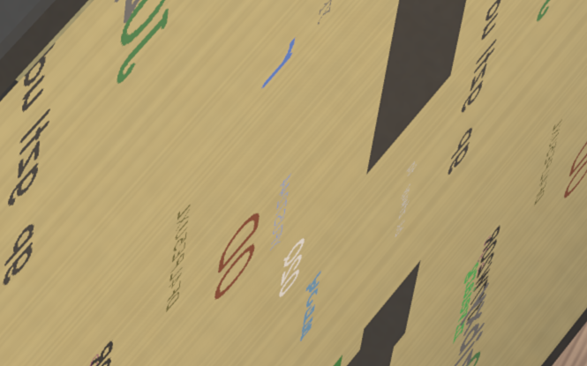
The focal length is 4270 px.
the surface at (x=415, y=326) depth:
0.76 m
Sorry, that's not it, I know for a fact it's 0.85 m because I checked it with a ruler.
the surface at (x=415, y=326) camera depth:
0.85 m
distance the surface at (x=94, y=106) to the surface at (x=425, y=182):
0.2 m
